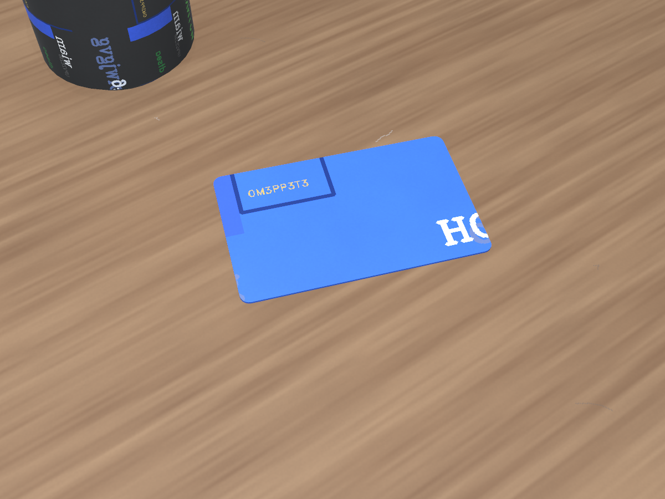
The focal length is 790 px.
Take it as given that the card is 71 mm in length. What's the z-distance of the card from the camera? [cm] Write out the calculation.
Physical size ≈ 7.1 cm (as stated)
Opposite edges: (227, 241), (466, 189)
Size in the image = √((466 − 227)² + (241 − 189)²) = 245 px
Distance from the camera = focal length × physical size ÷ size in the image = 790 × 7.1 ÷ 245 = 22.9 cm
